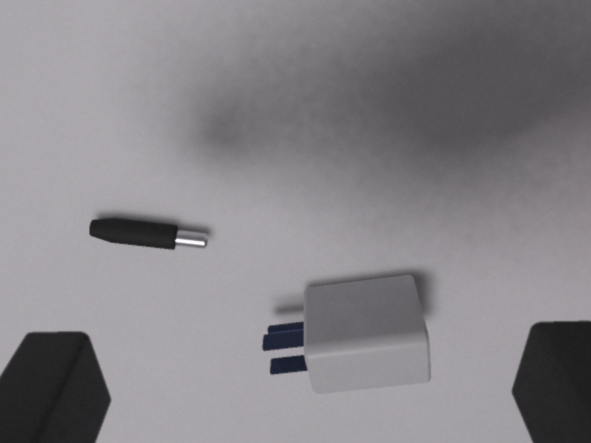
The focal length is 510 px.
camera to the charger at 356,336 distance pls 16.4 cm
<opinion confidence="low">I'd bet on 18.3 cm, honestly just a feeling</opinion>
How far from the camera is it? 16.4 cm
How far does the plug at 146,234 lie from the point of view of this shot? 16.9 cm
